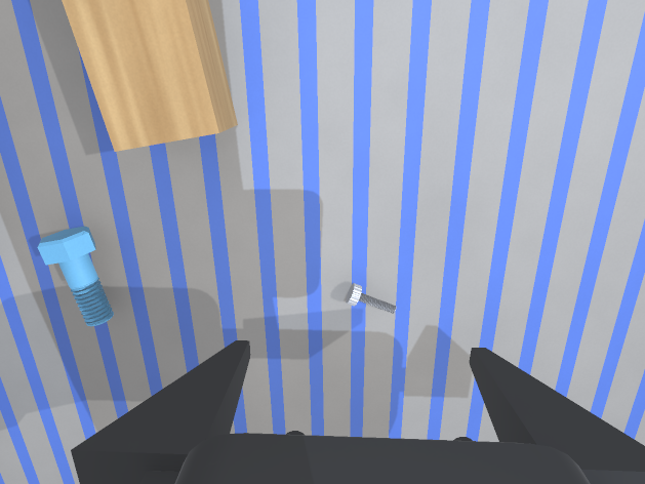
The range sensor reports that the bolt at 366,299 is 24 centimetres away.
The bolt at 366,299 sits 24 centimetres from the camera.
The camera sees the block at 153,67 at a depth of 16.9 centimetres.
